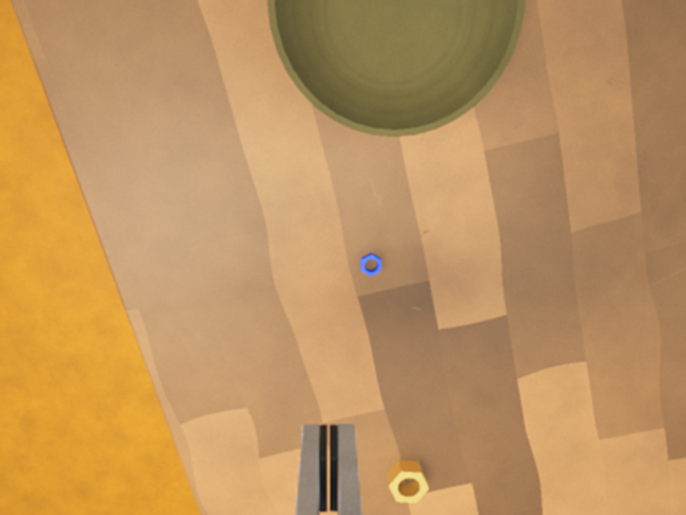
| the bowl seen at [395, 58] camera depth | 22.4cm |
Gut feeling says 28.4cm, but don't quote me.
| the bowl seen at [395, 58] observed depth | 22.4cm |
